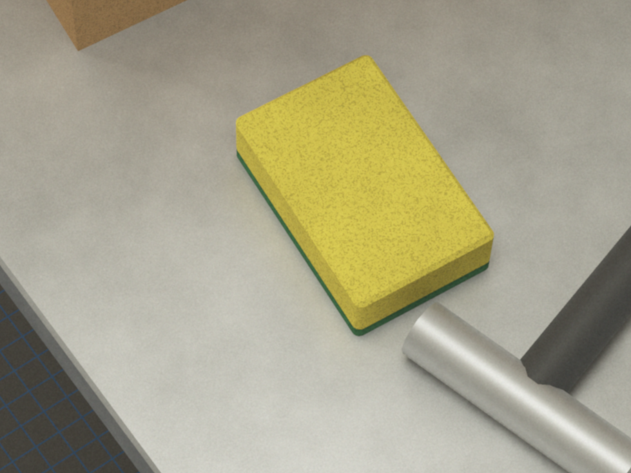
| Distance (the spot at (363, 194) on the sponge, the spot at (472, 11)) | 13 cm |
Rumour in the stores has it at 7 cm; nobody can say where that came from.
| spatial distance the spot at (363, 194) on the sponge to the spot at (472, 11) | 13 cm |
